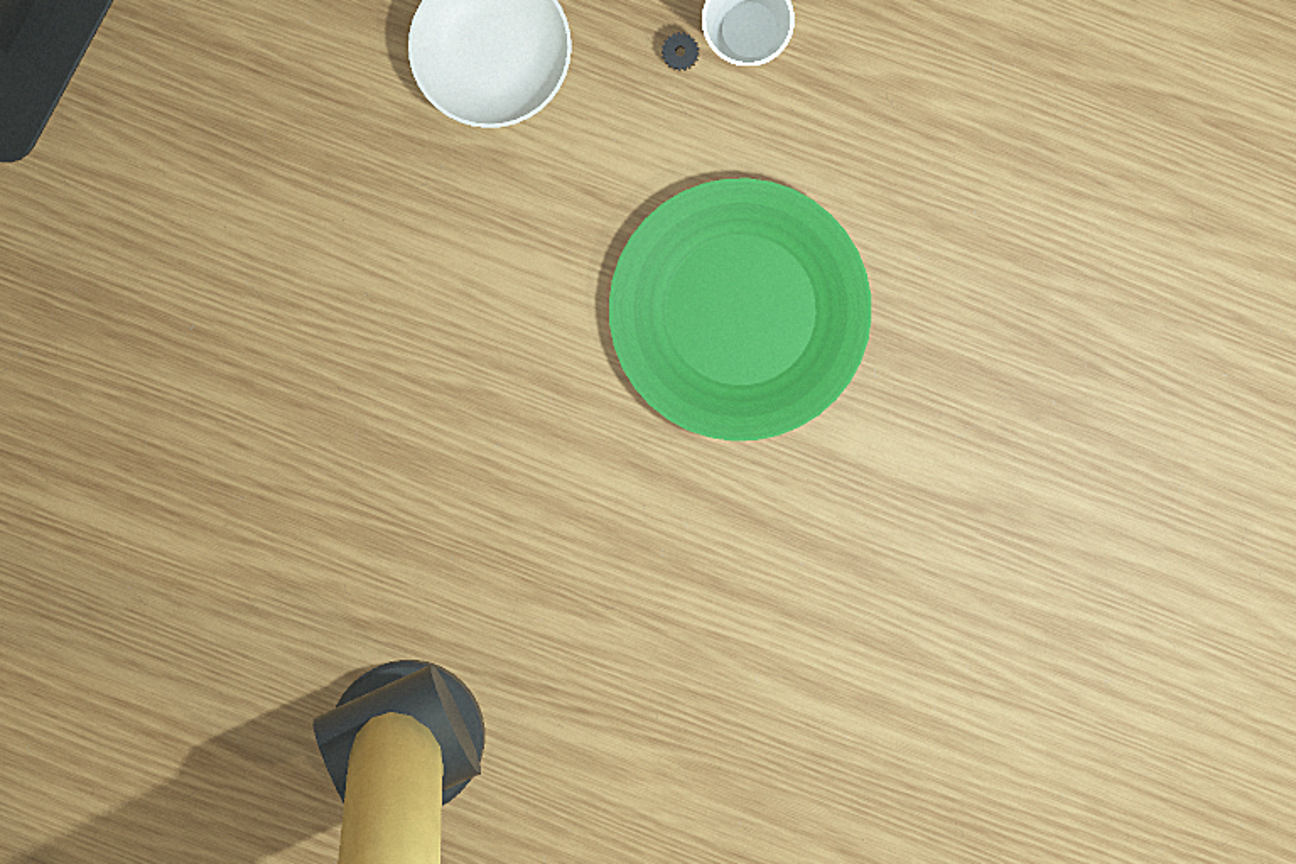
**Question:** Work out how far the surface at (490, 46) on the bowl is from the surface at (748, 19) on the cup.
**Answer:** approx. 0.7 feet

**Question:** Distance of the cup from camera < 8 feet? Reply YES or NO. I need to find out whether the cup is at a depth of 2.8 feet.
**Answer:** NO

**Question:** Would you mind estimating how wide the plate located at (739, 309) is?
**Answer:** approx. 0.7 feet

